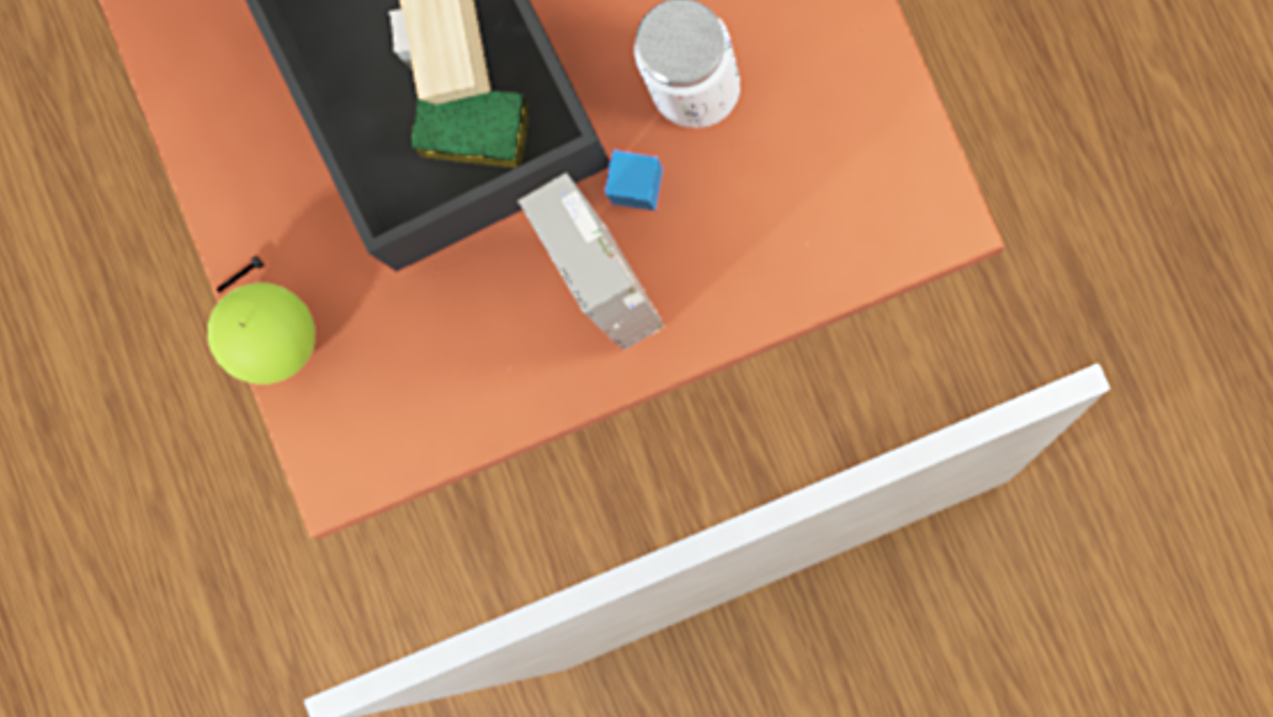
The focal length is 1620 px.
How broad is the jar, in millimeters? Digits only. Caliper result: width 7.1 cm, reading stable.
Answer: 71
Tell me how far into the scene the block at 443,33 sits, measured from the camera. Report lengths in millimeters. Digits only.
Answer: 1285
